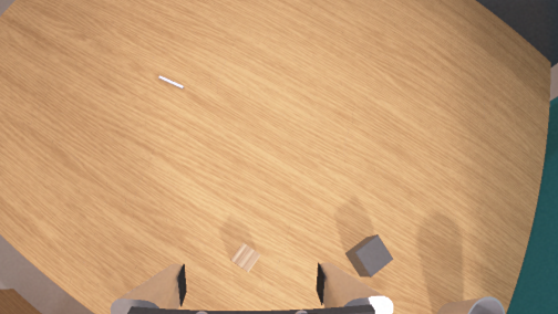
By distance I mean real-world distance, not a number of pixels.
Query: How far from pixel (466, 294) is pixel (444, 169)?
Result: 187 millimetres
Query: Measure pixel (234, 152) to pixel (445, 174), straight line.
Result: 308 millimetres
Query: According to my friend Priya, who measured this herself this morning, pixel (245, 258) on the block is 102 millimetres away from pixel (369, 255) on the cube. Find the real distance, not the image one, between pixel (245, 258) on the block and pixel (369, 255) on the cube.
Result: 102 millimetres
